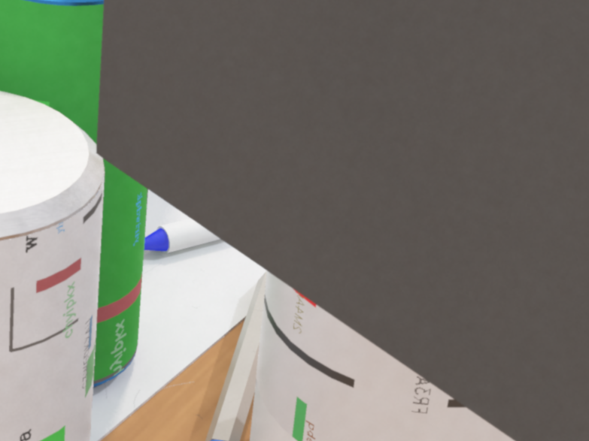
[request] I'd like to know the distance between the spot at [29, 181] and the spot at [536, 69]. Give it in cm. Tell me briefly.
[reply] approx 19.4 centimetres
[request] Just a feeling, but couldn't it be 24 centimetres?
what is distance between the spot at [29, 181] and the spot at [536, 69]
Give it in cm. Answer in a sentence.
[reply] It's about 19.4 centimetres.
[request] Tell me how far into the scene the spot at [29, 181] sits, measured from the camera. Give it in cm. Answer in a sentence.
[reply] The depth is 48.1 centimetres.
